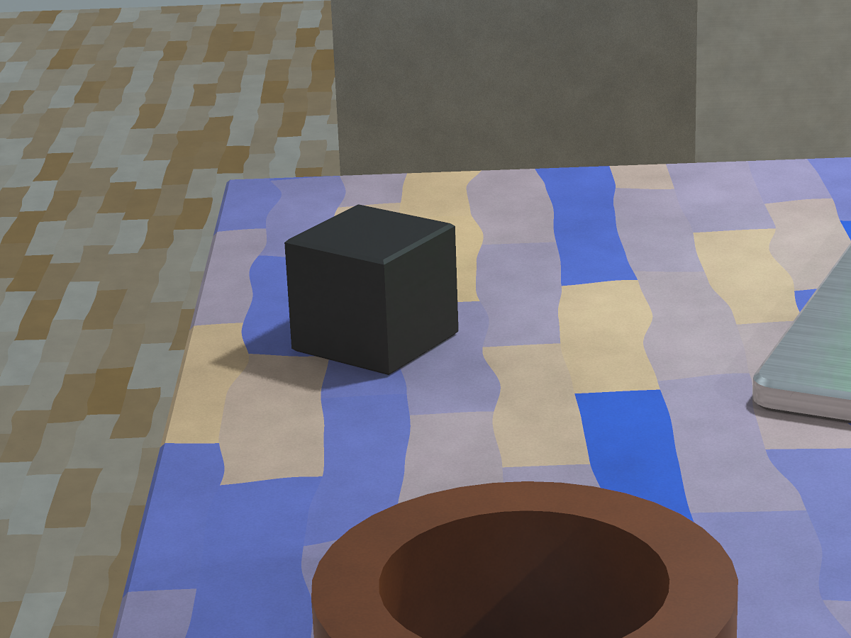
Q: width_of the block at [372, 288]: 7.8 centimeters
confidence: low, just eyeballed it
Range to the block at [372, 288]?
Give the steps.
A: Physical size ≈ 6.5 cm
Opposite edges: (288, 292), (457, 286)
Size in pixels = sqrt((457 - 288)^2 + (292 - 286)^2) = 169 px
Focal length ≈ 2090 px
Depth = focal length * physical size / size in pixels = 2090 * 6.5 / 169 = 80.4 cm
